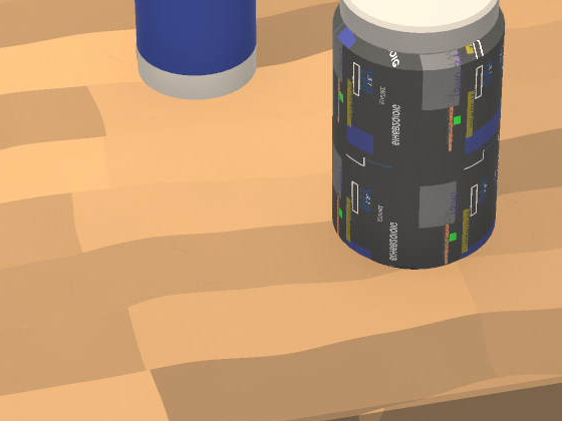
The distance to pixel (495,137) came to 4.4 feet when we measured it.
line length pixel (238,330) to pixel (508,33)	0.9 feet.
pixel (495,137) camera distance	4.4 feet.
